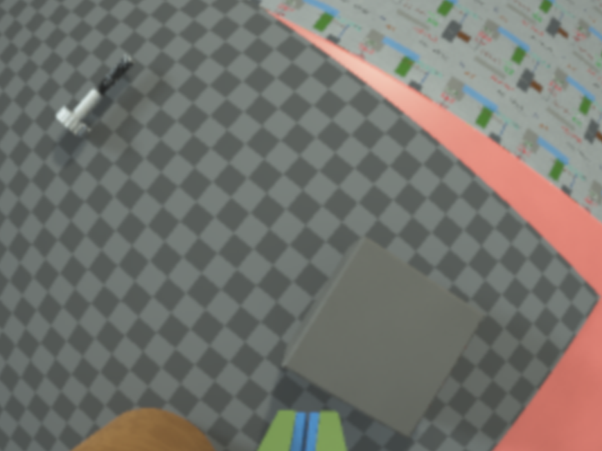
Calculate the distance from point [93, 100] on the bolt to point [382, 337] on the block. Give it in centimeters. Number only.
13.9
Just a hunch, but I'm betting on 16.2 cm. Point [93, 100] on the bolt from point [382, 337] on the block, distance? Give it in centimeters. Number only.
13.9
